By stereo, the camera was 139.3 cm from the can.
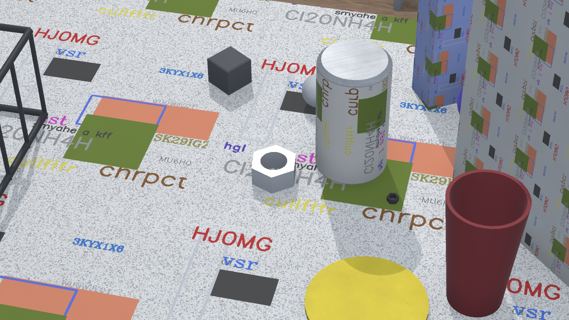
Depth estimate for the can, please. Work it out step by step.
Depth ≈ 139.3 cm, as given
Answer: 139.3 cm
